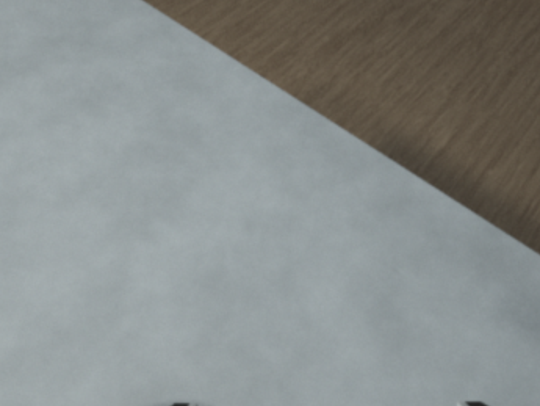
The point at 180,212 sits 479 millimetres from the camera.
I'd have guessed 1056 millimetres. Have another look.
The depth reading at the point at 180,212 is 479 millimetres.
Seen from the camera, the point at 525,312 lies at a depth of 440 millimetres.
